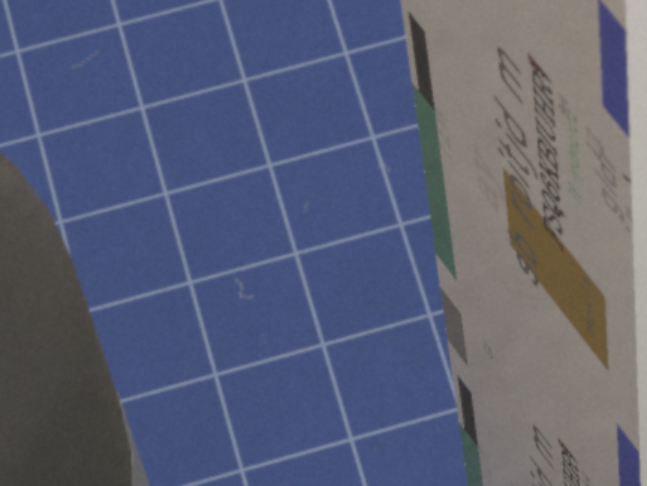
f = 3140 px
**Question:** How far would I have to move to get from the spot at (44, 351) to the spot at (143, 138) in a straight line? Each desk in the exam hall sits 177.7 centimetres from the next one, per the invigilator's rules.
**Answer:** 18.3 centimetres

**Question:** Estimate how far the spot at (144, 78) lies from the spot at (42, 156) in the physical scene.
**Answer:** 1.7 centimetres

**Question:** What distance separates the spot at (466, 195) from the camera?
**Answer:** 29.9 centimetres

